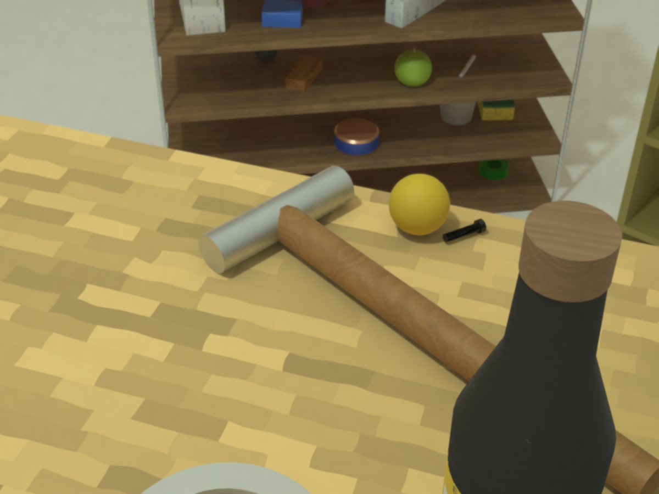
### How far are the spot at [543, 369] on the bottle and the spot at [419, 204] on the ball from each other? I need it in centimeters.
32

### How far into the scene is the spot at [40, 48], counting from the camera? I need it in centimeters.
259

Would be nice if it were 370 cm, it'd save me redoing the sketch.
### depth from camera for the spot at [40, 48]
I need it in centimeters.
259

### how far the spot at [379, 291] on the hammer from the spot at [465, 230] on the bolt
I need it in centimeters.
10

